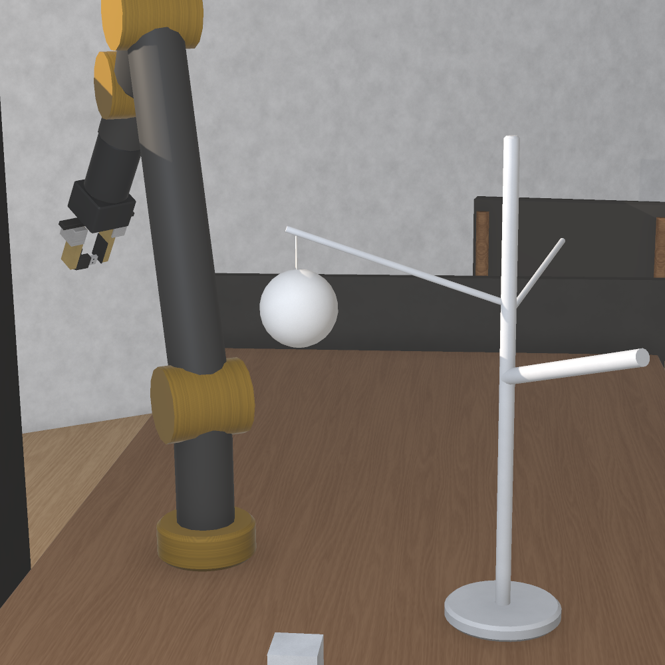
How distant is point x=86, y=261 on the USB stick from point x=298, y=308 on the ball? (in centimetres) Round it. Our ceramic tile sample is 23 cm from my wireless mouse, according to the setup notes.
About 63 cm
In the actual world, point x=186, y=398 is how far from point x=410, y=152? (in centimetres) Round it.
About 346 cm
